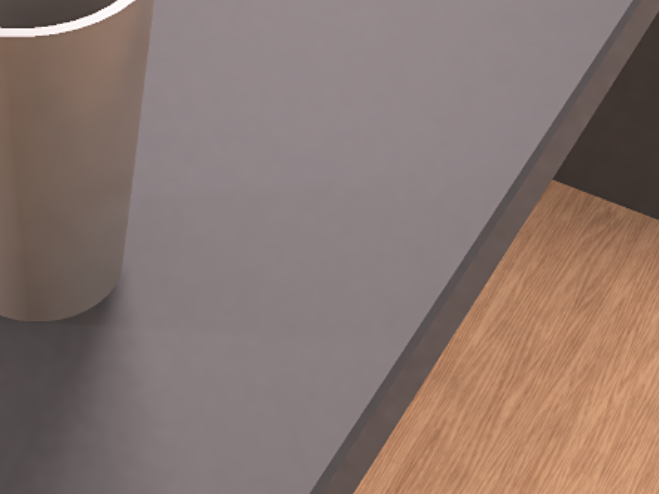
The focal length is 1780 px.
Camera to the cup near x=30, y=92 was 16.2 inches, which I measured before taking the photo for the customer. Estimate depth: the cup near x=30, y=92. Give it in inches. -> 16.2 inches
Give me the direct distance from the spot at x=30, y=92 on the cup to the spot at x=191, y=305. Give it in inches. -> About 3.8 inches
